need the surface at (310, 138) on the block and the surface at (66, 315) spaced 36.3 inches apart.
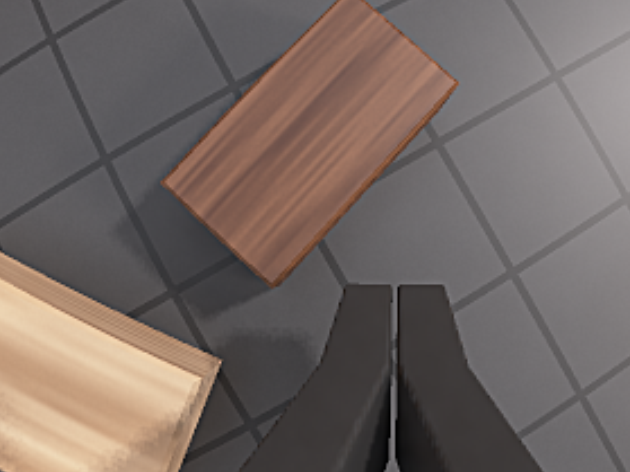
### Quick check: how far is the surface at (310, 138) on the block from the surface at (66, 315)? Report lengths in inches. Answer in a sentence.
The distance from the surface at (310, 138) on the block to the surface at (66, 315) is 2.4 inches.

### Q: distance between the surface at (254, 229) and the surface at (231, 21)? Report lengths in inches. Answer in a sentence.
Taking depth into account, the surface at (254, 229) and the surface at (231, 21) are 2.4 inches apart.

